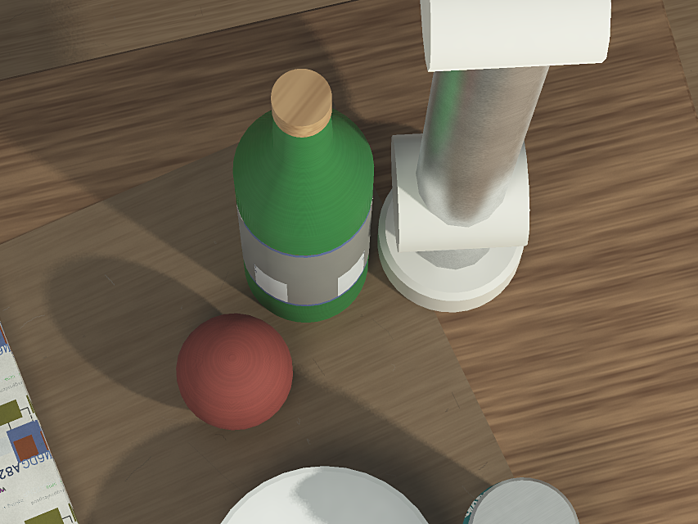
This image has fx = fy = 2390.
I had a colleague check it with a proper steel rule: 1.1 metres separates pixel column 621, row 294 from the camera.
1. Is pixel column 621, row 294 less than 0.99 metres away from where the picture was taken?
No
